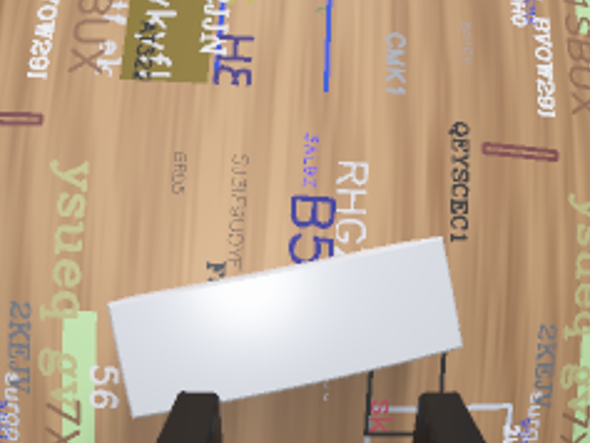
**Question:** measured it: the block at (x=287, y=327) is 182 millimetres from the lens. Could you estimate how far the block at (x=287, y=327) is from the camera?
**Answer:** Depth: 182 millimetres.

